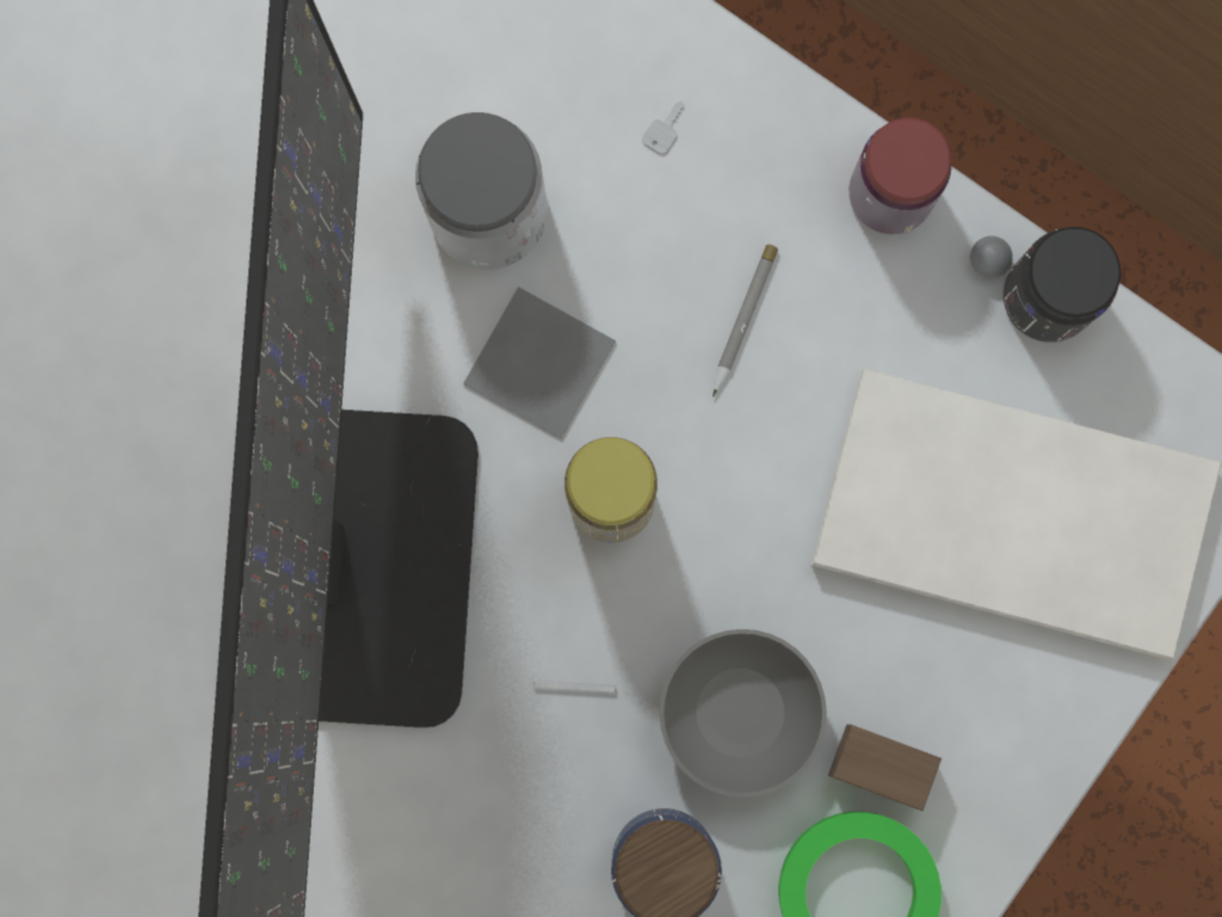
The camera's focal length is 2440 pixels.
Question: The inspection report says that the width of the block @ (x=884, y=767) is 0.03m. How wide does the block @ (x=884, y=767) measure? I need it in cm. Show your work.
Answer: Real size ≈ 3.0 cm (your figure)
So the width is 3.0 cm.
